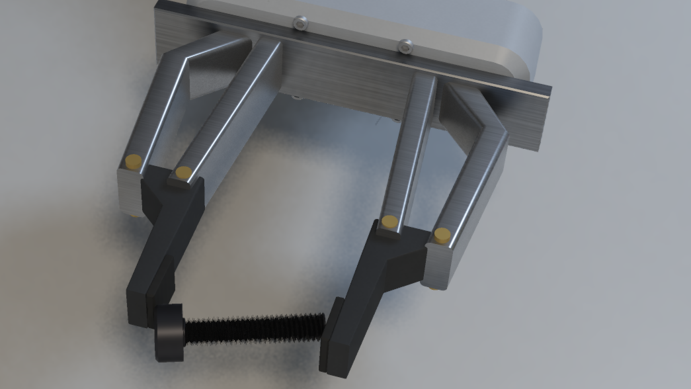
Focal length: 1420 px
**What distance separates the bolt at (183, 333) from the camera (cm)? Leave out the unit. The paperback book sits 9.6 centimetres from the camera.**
37.2

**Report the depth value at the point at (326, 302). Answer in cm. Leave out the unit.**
50

